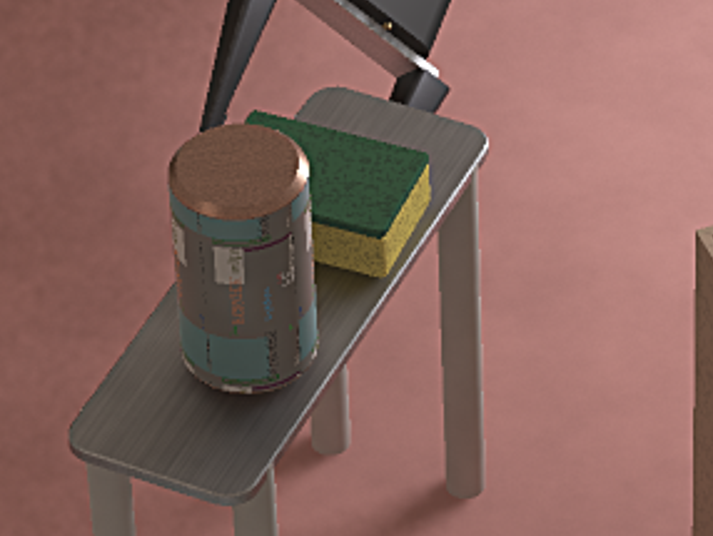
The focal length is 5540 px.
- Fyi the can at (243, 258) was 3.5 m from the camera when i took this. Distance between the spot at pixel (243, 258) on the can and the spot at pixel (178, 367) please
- I get 0.14 m.
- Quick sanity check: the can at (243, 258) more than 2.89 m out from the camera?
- yep
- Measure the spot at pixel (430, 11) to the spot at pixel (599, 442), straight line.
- It comes to 0.34 m.
